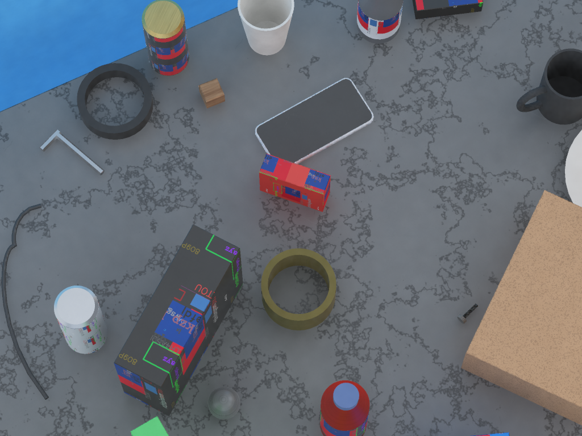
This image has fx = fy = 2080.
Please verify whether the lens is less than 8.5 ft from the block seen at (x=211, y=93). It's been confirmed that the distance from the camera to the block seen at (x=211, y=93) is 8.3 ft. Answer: Yep
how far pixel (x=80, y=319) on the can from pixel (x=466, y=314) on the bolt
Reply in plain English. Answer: I get 1.5 ft.
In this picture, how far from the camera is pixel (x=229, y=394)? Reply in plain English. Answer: The camera is 7.9 ft from pixel (x=229, y=394).
